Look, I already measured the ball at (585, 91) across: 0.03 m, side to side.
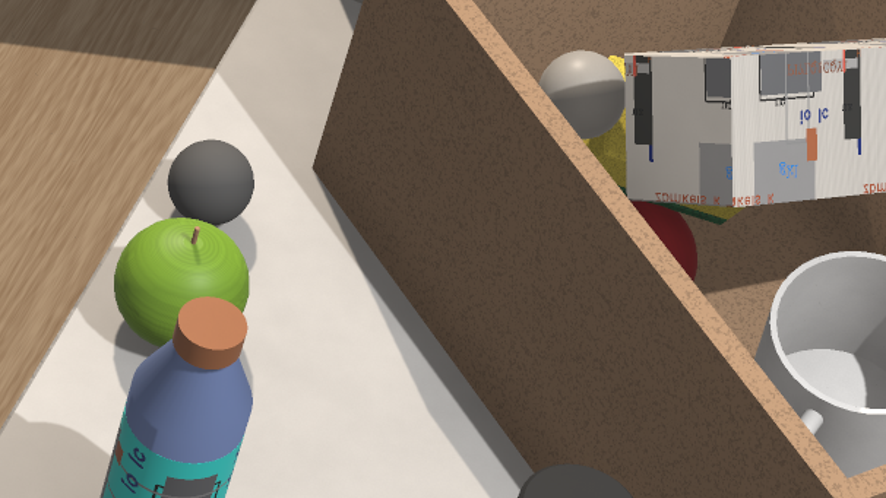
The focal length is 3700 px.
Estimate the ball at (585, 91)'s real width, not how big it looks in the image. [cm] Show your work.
Physical span = 3.0 cm (your figure)
There's nothing to calculate: the width is 3.0 cm.
